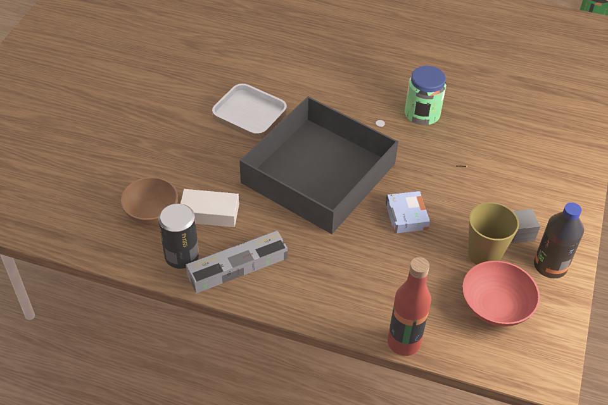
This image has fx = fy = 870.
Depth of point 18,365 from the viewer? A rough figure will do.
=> 2.5 metres
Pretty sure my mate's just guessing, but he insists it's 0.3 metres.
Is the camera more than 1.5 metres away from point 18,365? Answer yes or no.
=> Yes
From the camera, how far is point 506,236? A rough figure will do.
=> 1.7 metres
